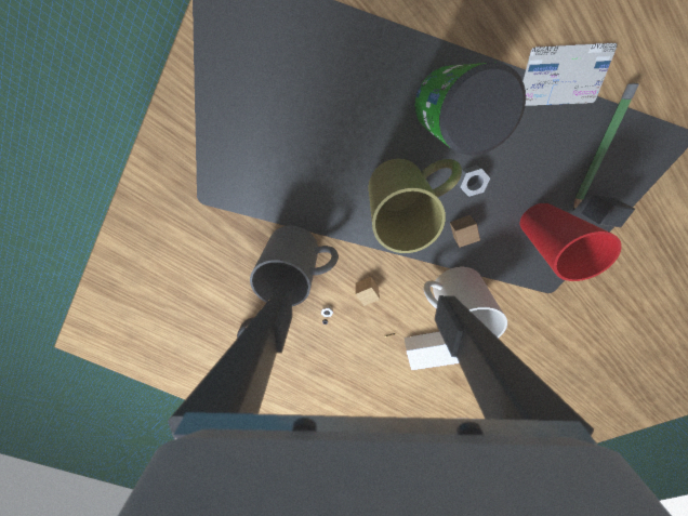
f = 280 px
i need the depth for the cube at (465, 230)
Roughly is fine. about 38 cm
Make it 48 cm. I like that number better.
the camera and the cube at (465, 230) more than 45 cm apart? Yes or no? no
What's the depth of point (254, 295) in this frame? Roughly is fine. about 50 cm
